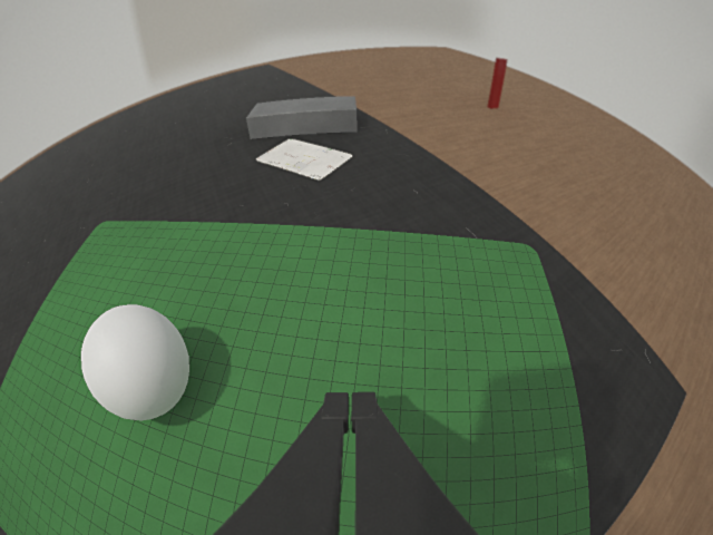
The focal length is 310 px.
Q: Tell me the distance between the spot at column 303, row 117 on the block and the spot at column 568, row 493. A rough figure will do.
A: 39 cm
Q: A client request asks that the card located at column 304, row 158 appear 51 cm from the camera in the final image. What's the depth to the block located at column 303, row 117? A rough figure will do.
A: 32 cm
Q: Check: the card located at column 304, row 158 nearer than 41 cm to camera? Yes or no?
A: yes
